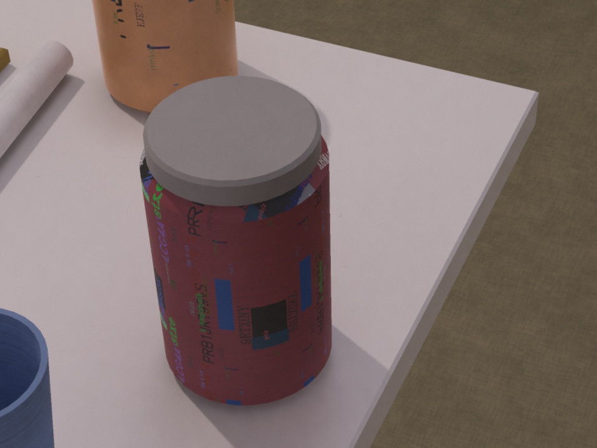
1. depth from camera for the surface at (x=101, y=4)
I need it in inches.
31.6 inches.
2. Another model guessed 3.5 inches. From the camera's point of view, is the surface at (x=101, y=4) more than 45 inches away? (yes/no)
No
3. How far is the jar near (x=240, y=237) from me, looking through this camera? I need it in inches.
Around 22.8 inches.
